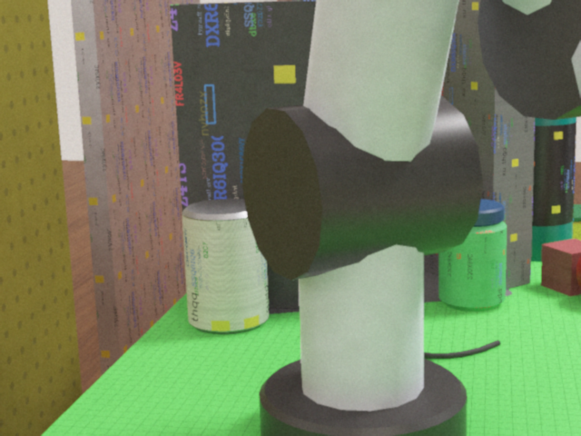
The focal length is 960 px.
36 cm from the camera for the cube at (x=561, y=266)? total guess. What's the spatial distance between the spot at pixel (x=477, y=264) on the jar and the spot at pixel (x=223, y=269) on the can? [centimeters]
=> 23.3 cm
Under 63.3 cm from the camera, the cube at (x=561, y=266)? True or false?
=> false
